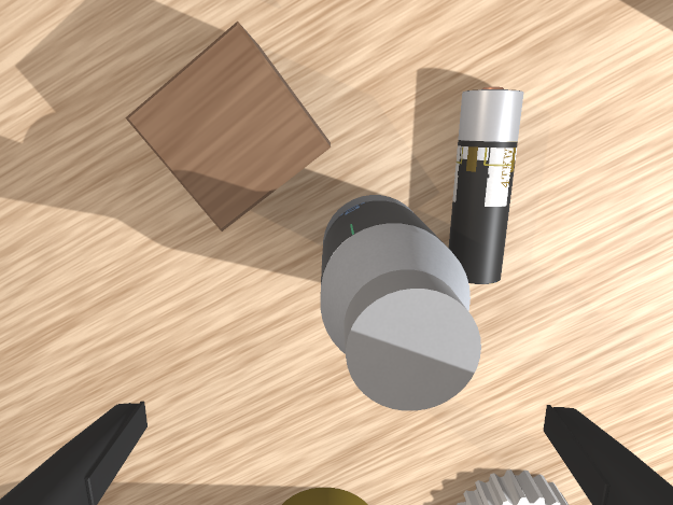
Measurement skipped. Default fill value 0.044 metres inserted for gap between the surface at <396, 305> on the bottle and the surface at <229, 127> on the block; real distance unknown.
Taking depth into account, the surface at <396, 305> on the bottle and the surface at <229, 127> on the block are 0.075 metres apart.
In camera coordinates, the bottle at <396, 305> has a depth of 0.097 metres.
